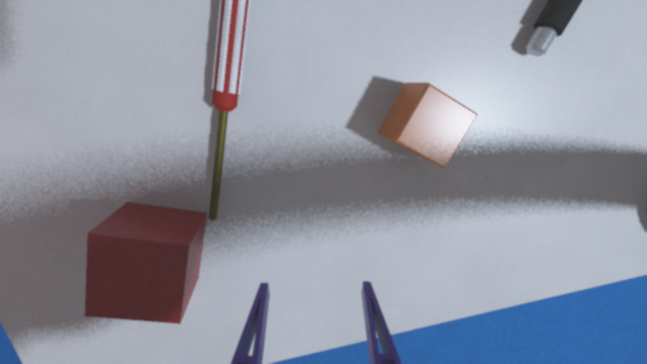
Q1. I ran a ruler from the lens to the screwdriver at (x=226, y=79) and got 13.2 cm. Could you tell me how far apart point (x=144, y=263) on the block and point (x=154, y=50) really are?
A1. 8.3 cm

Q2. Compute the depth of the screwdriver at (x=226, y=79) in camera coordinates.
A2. 13.2 cm

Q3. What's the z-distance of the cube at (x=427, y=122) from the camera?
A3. 13.2 cm

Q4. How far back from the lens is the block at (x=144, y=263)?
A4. 12.3 cm

